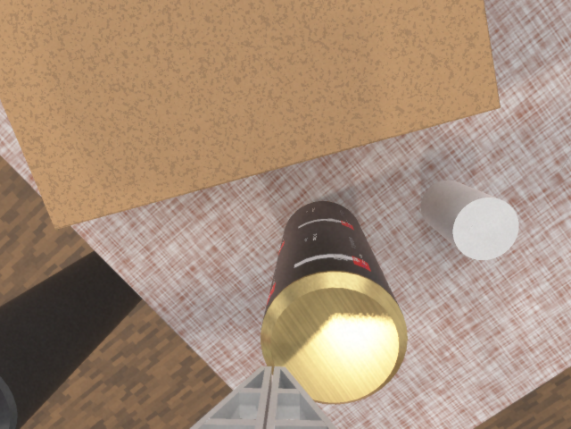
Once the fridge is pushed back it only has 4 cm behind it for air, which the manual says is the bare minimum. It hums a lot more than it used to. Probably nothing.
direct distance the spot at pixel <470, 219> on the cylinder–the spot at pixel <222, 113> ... 13.4 cm.
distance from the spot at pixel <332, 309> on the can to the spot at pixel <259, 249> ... 14.3 cm.
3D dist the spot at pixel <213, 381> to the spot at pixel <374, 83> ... 131.7 cm.
